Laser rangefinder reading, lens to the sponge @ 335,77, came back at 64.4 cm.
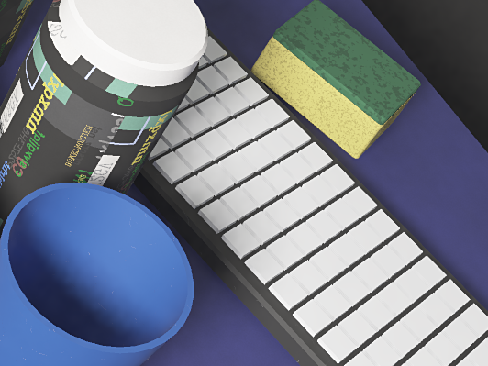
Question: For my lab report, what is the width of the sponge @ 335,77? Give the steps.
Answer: Depth = 64.4 cm (given)
Opposite edges: (277, 29), (391, 123)
Apparent span = √((391 − 277)² + (123 − 29)²) = 148 px
Focal length ≈ 1440 px
Actual span = depth × apparent span ÷ focal length = 64.4 × 148 ÷ 1440 = 6.6 cm
